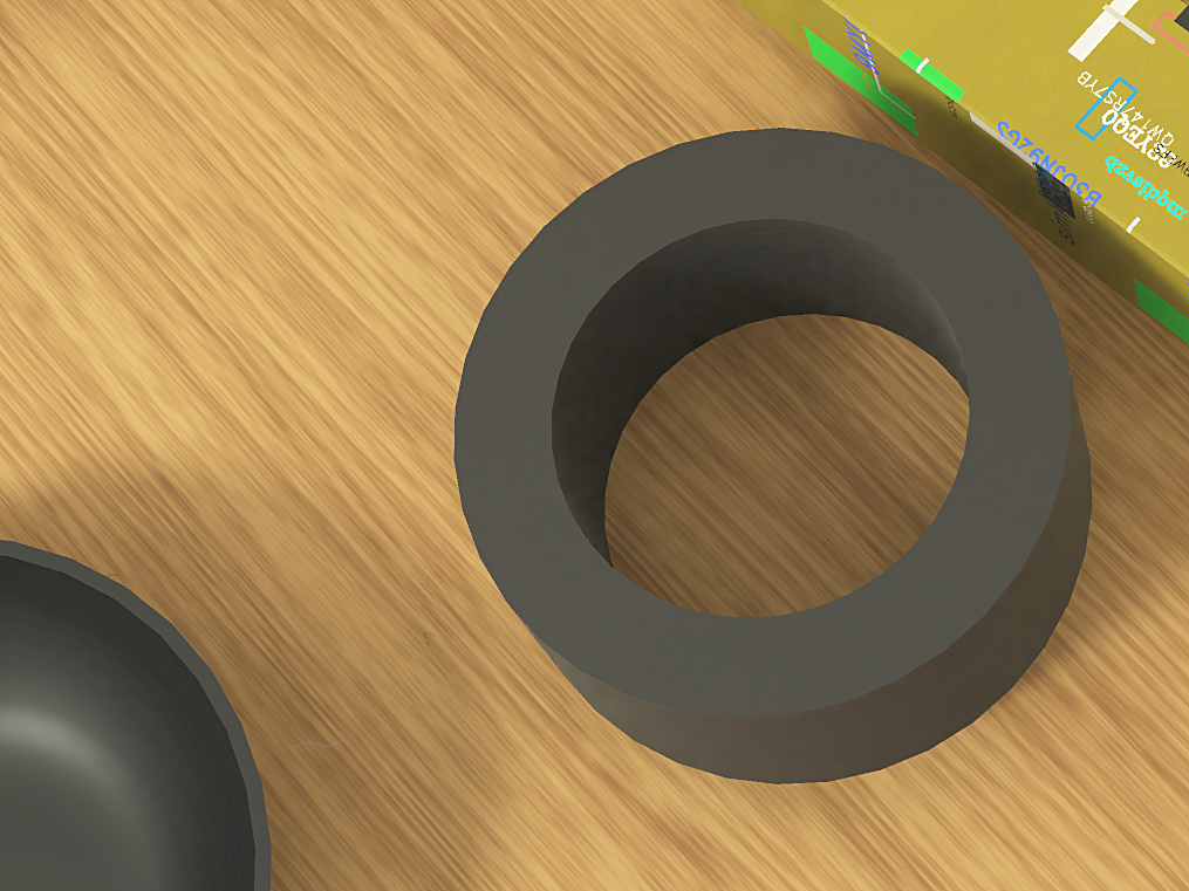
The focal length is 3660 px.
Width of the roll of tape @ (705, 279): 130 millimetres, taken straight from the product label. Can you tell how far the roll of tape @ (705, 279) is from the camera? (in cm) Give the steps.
Actual span = 13.0 cm, as given
Endpoints: (470, 529), (1073, 387)
Span in pixels = √((1073 - 470)² + (529 - 387)²) = 619 px
Depth = focal length · actual span / span in pixels = 3660 · 13.0 / 619 = 76.9 cm
